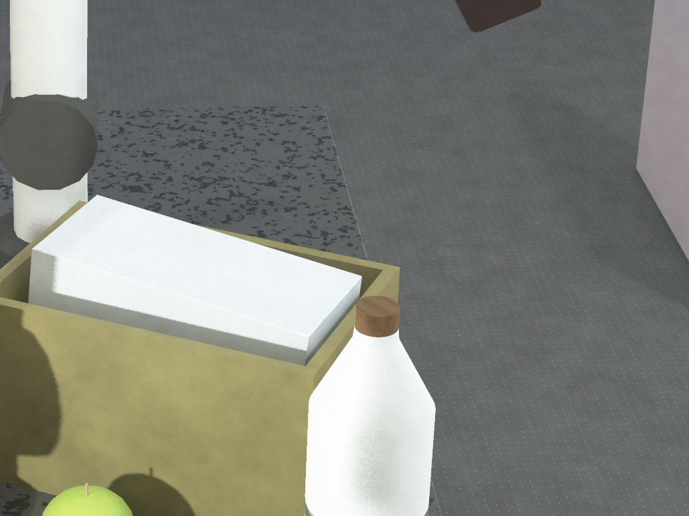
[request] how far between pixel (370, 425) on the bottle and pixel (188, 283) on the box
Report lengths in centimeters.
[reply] 33 centimeters
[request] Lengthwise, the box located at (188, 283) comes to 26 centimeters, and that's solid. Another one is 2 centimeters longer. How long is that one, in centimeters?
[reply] 28 centimeters
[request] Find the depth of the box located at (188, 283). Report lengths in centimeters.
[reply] 181 centimeters
